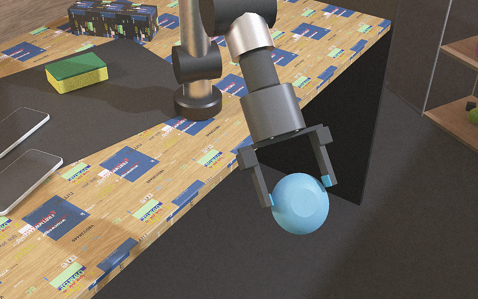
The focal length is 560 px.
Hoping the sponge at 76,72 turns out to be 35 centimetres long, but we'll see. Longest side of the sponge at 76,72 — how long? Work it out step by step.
Depth ≈ 121.6 cm
Edge pixels: (48, 81), (106, 64)
Size in the image = sqrt((106 - 48)^2 + (81 - 64)^2) = 60 px
True size = depth * size in the image / focal length = 121.6 * 60 / 560 = 13.0 cm
